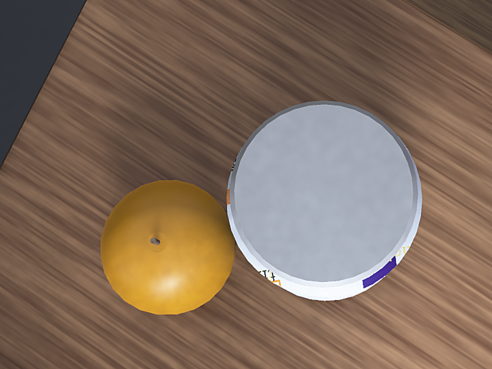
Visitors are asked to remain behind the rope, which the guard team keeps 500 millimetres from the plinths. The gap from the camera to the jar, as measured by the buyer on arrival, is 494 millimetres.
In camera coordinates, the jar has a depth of 494 millimetres.
